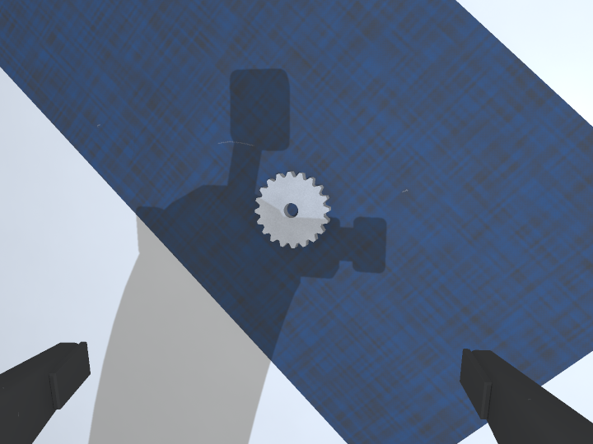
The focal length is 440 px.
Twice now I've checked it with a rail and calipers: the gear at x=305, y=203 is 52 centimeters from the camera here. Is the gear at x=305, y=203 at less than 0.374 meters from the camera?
Nope

